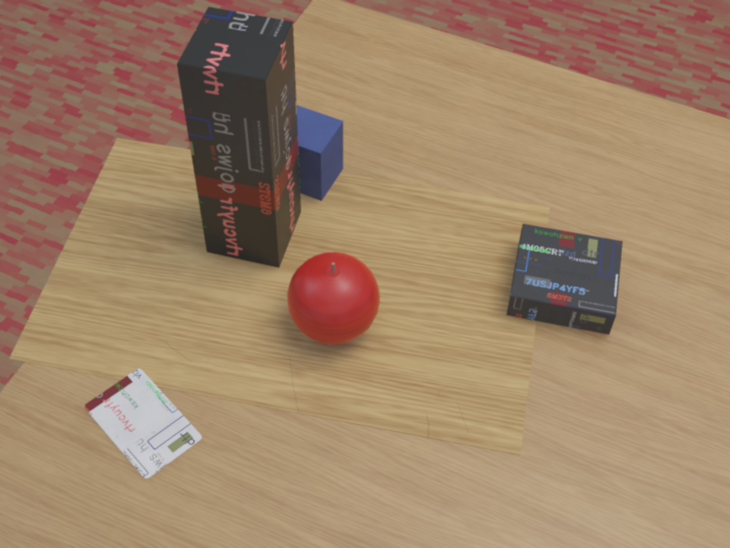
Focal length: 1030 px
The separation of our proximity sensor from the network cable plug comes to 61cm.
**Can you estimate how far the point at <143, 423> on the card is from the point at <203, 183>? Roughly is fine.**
I get 20cm.

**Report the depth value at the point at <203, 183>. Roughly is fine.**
84cm, roughly.

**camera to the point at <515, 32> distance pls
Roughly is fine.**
Somewhere near 250cm.

